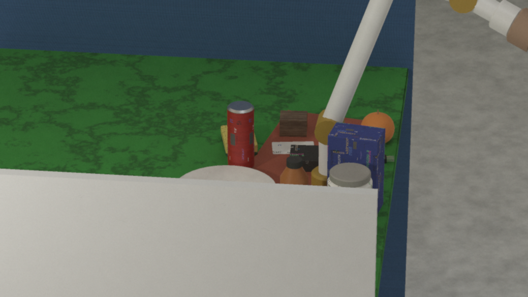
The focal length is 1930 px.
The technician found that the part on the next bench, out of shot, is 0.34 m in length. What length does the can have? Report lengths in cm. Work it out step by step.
Distance from the camera ~ 381.6 cm
Edges: (240, 100), (241, 166)
Size in the image = sqrt((241 - 240)**2 + (166 - 100)**2) = 66 px
True size = distance from the camera * size in the image / focal length = 381.6 * 66 / 1930 = 13.0 cm
